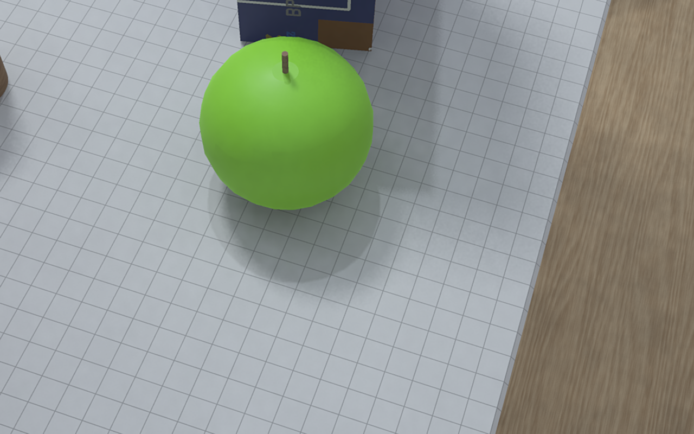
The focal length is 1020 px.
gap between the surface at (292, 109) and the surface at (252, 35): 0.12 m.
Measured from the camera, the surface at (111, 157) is 0.5 m away.
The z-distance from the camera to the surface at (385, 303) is 0.46 m.
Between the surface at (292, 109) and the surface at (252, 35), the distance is 0.12 m.
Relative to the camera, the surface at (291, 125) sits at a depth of 0.43 m.
